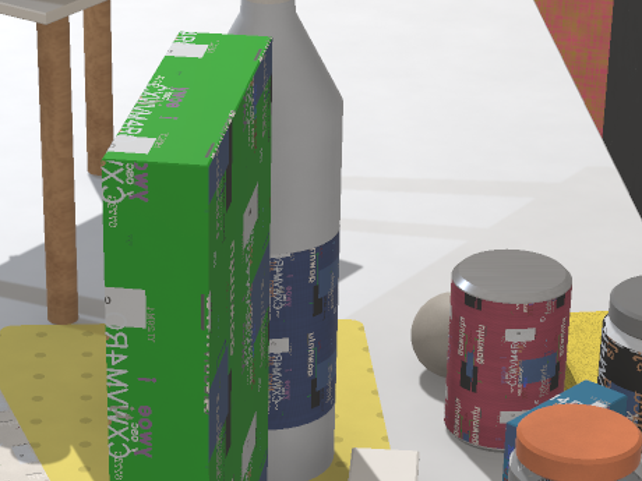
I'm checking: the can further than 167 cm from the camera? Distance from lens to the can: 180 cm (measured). yes
